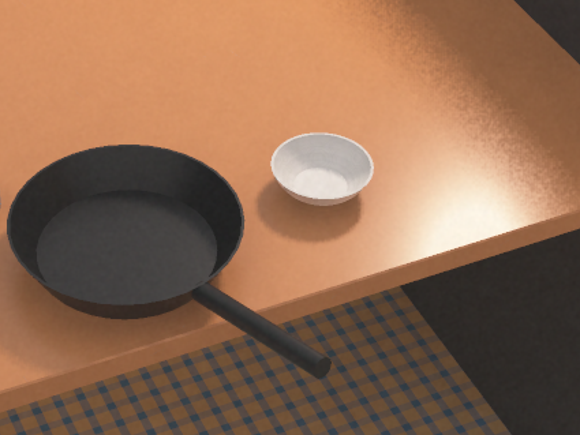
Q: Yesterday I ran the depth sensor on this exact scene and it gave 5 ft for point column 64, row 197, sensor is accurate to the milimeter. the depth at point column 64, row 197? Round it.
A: It's 5 ft.
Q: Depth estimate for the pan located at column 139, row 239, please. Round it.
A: Depth: 5 ft.
